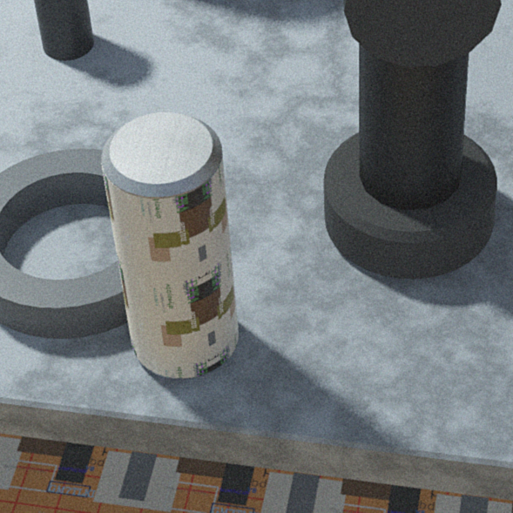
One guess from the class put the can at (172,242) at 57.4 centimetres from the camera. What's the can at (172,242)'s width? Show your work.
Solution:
Depth ≈ 70.1 cm
Edge pixels: (115, 251), (230, 240)
Span in pixels = √((230 - 115)² + (251 - 240)²) = 116 px
Focal length ≈ 1550 px
True span = depth · span in pixels / focal length = 70.1 · 116 / 1550 = 5.2 cm
